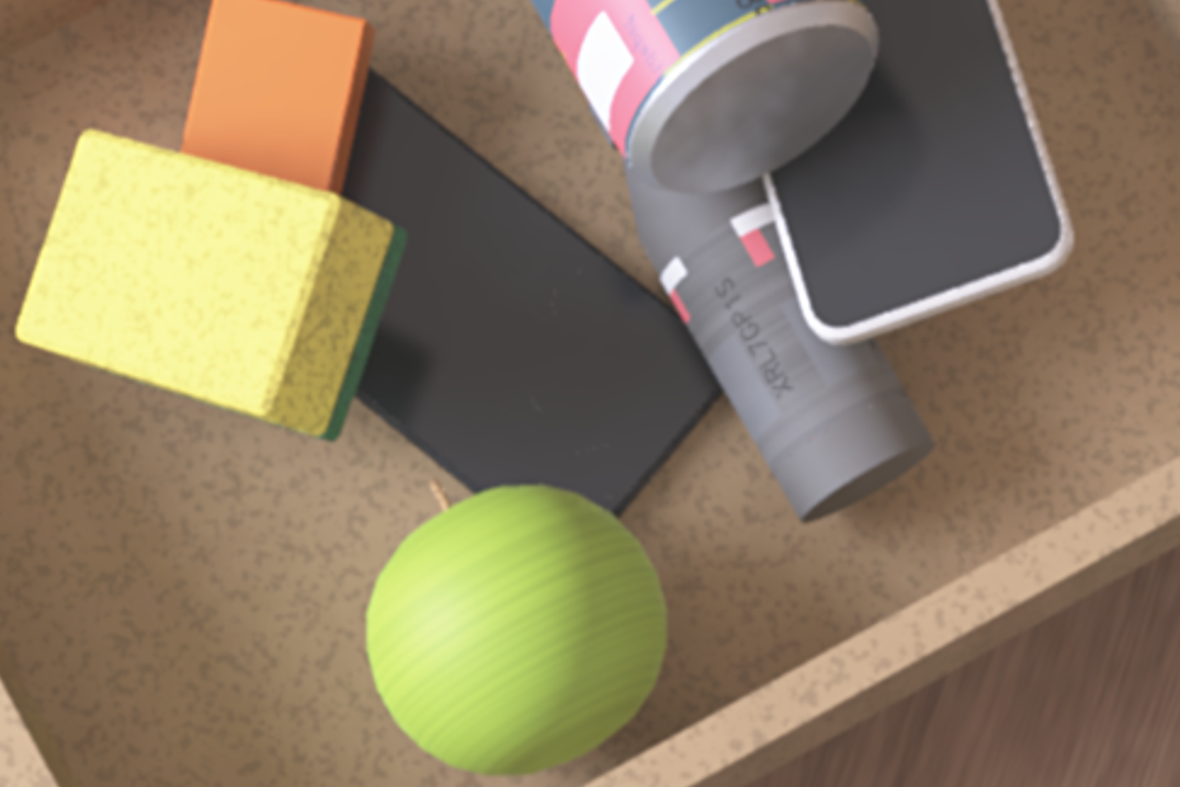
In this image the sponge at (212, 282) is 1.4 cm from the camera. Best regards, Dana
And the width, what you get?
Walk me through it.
1.4 cm can't be right, so I'll go by the picture.
Distance ≈ 93.0 cm
Opposite edges: (176, 392), (249, 173)
Apparent span = √((249 - 176)² + (392 - 173)²) = 231 px
Focal length ≈ 3580 px
True span = distance · apparent span / focal length = 93.0 · 231 / 3580 = 6.0 cm
